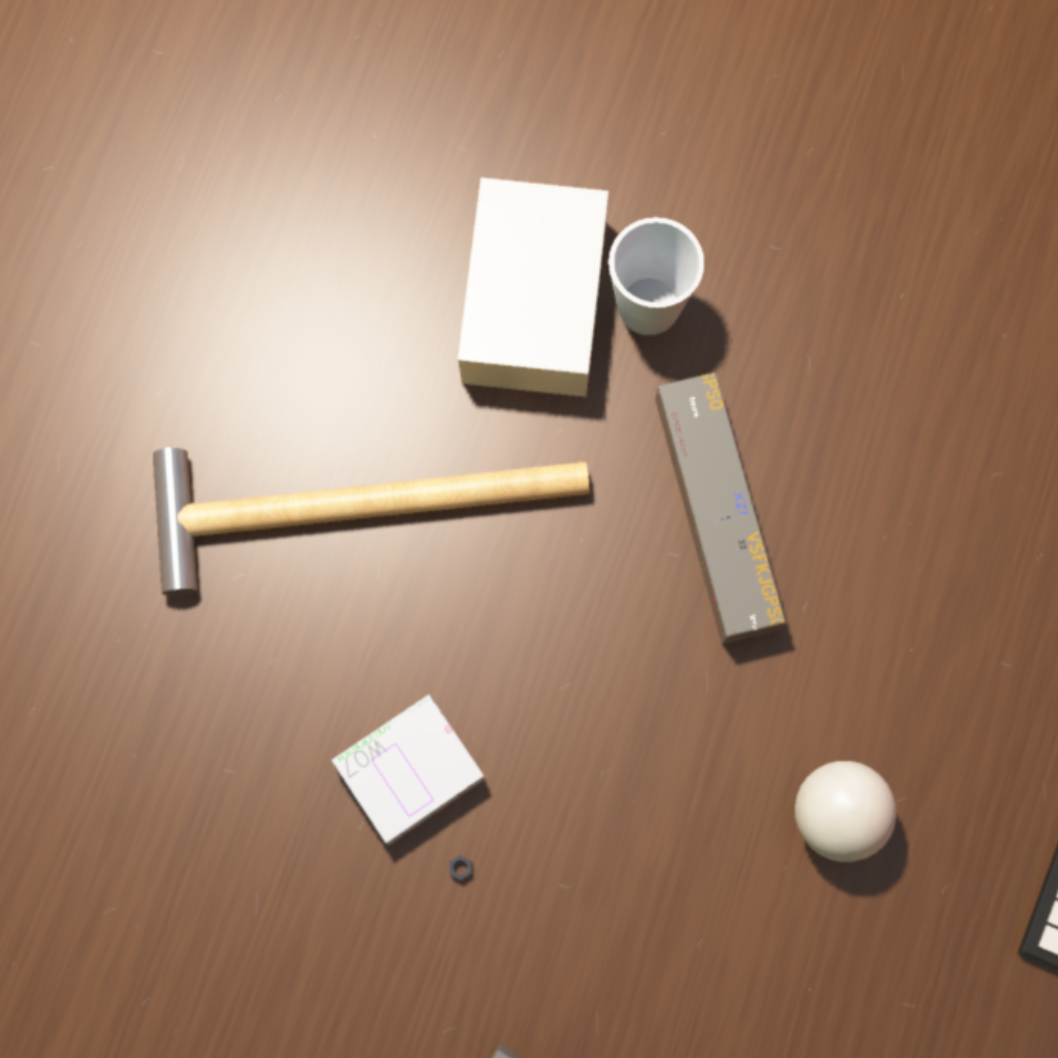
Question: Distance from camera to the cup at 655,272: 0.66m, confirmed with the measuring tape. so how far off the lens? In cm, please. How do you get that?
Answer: Depth = 66.0 cm, as given
There's nothing to calculate: the depth is 66.0 cm.
